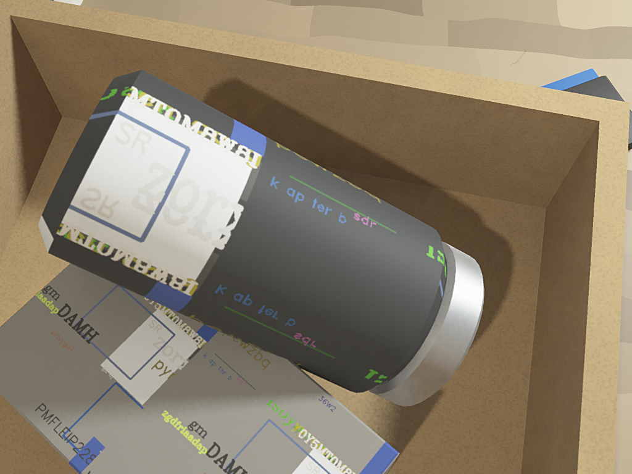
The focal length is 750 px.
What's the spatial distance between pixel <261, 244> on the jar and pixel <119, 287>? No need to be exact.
6 cm

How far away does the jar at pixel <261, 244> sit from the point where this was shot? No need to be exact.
22 cm

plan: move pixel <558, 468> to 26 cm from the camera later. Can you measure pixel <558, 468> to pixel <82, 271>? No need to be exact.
17 cm

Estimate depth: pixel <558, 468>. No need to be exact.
25 cm

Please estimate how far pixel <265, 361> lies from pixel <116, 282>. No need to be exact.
5 cm

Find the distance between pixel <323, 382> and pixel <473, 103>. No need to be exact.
13 cm

